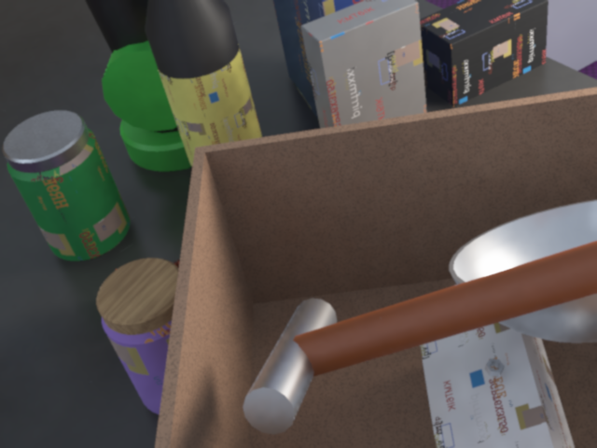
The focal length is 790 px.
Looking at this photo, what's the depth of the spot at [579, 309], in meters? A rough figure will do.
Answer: It's about 0.4 m away.
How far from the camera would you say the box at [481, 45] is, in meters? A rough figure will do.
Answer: Its depth is about 0.81 m.
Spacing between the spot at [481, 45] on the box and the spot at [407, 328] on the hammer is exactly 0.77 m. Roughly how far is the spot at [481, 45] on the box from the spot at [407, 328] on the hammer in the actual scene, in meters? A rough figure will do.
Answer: 0.77 m, going by the figure you gave.
